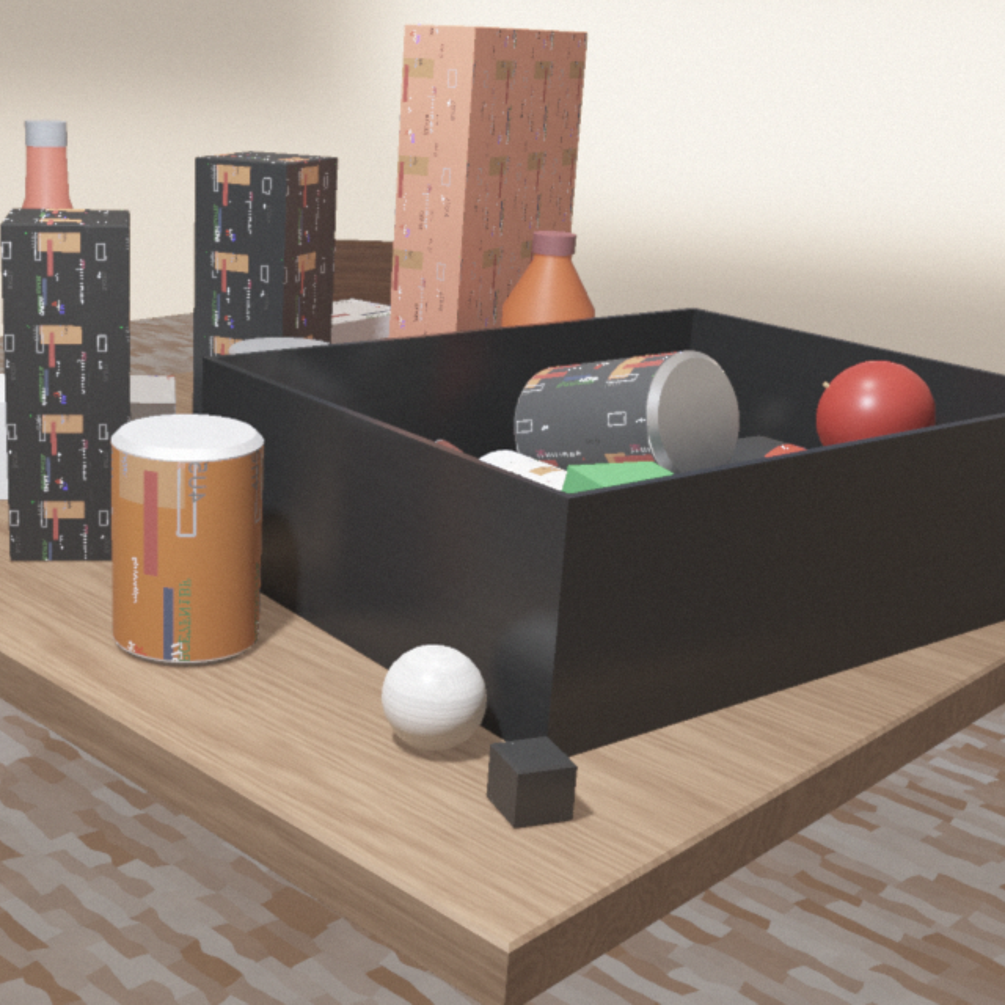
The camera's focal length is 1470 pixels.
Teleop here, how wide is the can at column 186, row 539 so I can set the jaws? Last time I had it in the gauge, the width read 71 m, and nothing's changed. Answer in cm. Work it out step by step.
71 m can't be right, so I'll go by the picture.
Depth ≈ 71.1 cm
Endpoints: (112, 540), (259, 540)
Span in pixels = 259 − 112 = 147 px
True span = depth × span in pixels ÷ focal length = 71.1 × 147 ÷ 1470 = 7.1 cm
